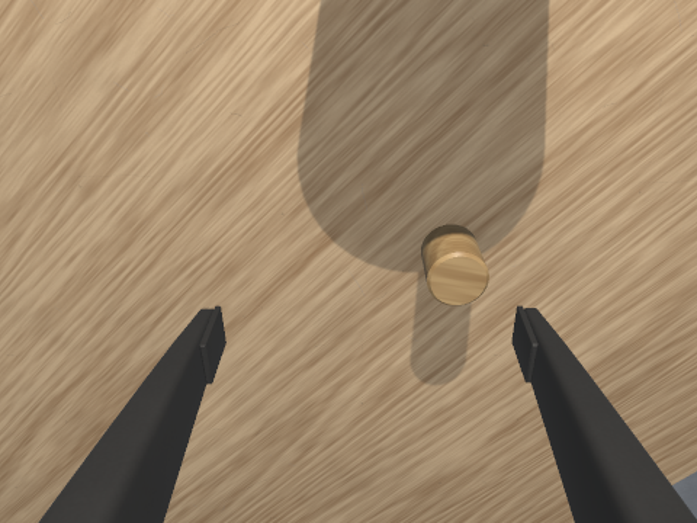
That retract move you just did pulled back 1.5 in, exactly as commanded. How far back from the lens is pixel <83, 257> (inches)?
The depth is 10.9 in.
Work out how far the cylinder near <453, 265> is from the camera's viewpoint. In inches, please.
Maybe 9.6 in.
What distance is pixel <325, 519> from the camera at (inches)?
It's roughly 14.3 in from the lens.
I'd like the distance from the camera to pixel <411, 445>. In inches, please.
Depth: 13.1 in.
